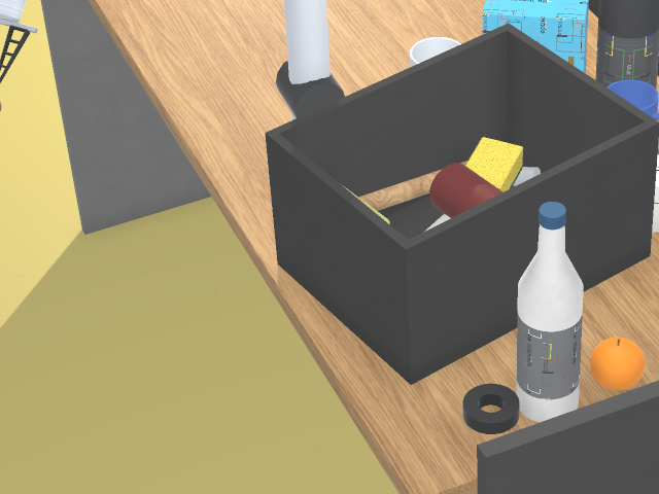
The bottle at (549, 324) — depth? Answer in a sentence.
The bottle at (549, 324) is at a depth of 7 feet.
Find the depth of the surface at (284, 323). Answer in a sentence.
The camera sees the surface at (284, 323) at a depth of 12 feet.
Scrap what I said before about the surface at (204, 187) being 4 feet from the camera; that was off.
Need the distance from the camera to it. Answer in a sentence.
In camera coordinates, the surface at (204, 187) has a depth of 13 feet.
